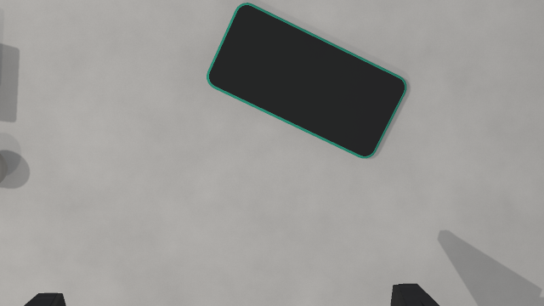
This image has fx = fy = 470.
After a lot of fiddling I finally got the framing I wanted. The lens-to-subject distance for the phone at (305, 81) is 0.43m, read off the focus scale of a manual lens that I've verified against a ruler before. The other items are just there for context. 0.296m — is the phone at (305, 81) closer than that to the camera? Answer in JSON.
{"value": false}

